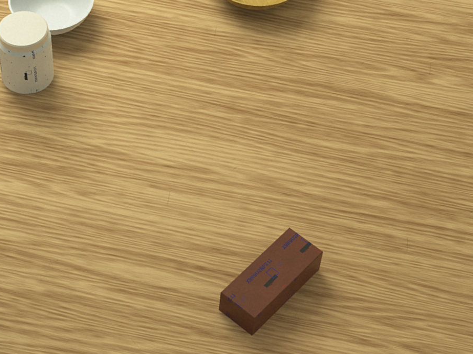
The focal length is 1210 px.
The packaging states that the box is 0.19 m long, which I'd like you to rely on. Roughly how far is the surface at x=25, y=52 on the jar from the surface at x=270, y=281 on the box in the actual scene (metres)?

0.63 m

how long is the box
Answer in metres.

I'll go with the given 0.19 m.

